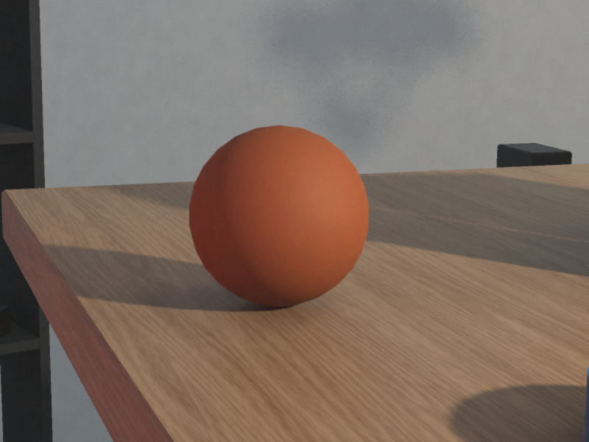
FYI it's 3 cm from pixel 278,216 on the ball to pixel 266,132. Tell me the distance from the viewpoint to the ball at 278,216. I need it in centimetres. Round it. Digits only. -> 35
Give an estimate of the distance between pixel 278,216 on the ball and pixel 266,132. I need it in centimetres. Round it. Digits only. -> 3
